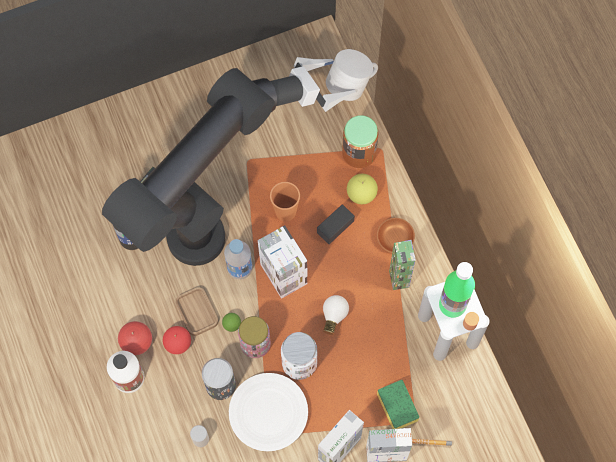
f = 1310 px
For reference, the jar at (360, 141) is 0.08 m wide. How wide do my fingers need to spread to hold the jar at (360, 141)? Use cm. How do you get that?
True size: about 8.0 cm, as given
Answer: 8.0 cm
